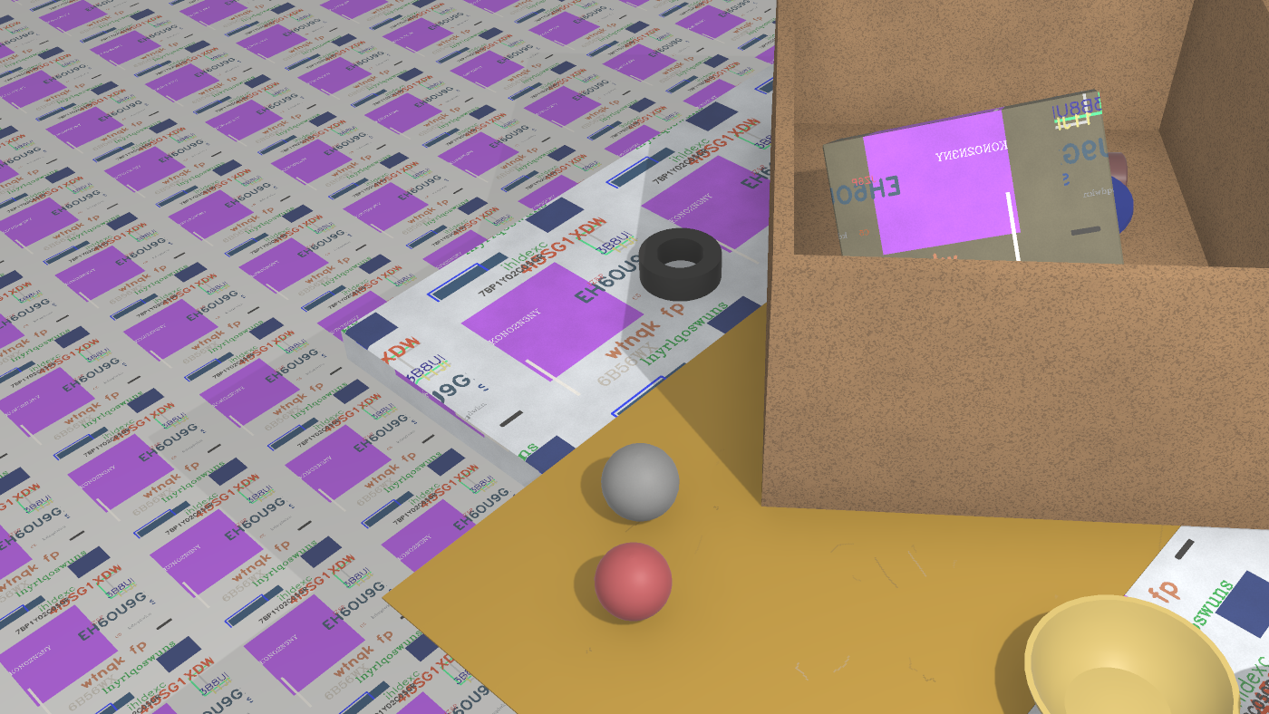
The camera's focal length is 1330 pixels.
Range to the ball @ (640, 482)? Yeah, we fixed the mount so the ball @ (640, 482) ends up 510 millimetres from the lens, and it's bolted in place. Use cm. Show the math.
Distance from the camera = 51.0 cm (from the question)
Answer: 51.0 cm
